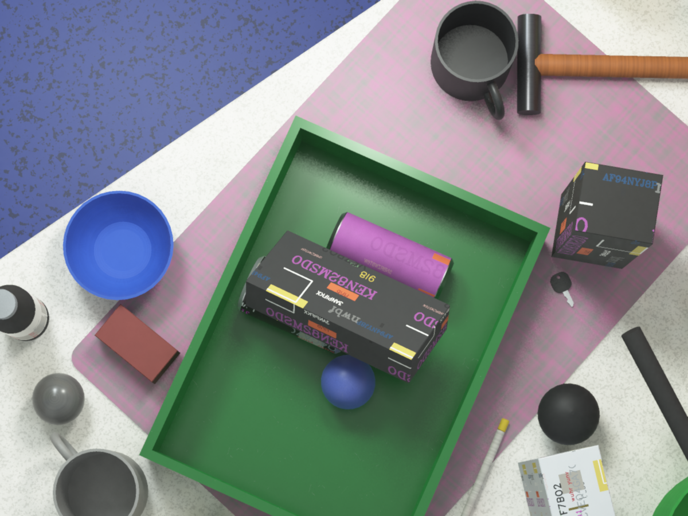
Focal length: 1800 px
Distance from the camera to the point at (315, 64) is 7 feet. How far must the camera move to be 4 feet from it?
3 feet
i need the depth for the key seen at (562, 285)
7 feet
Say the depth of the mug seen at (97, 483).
7 feet
